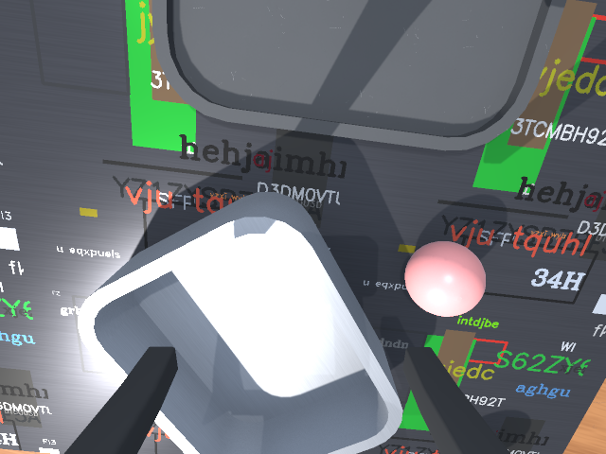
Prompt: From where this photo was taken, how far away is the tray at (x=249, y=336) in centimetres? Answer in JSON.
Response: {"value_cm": 21.5}

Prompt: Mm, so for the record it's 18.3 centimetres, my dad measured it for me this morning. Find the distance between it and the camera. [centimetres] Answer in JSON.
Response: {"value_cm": 18.3}

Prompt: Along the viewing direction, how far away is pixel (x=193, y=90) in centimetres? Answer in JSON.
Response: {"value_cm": 13.5}

